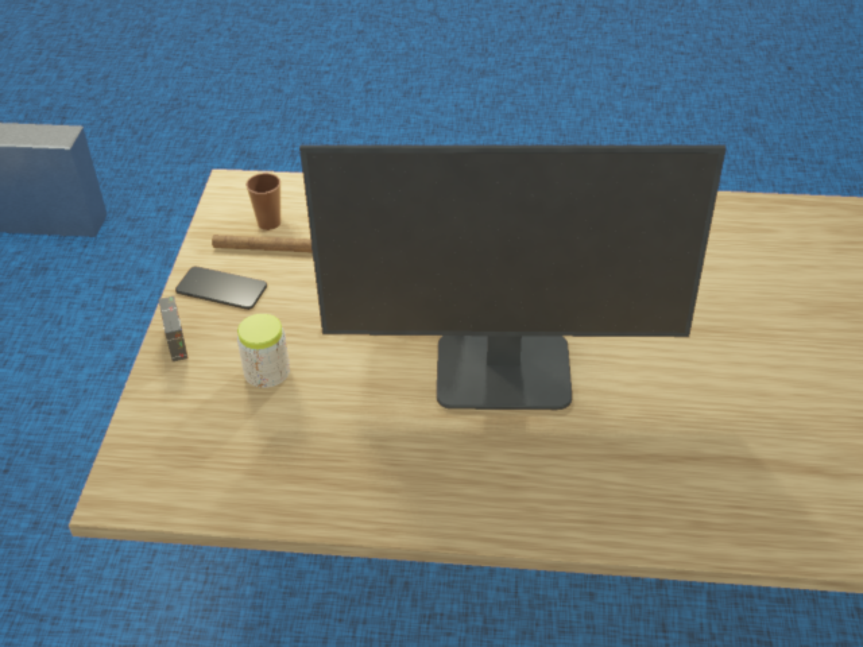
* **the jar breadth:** 0.07 meters
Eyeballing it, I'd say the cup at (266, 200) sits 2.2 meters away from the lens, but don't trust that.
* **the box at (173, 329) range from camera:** 1.84 meters
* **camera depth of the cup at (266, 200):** 2.08 meters
